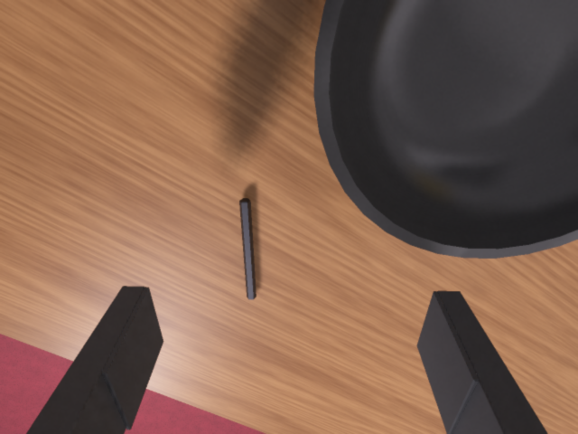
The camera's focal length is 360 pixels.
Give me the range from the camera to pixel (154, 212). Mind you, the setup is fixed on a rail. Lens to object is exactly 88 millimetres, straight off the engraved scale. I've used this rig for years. 88 millimetres
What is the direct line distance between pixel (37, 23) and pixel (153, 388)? 111 millimetres
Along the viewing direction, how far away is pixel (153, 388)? 124 millimetres
